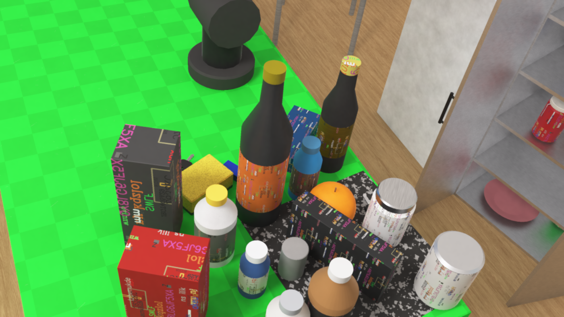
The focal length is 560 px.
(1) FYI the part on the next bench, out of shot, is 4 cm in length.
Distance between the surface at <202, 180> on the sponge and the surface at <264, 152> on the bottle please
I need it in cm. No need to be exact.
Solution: 18 cm
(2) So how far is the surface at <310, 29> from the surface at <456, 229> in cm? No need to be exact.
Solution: 133 cm
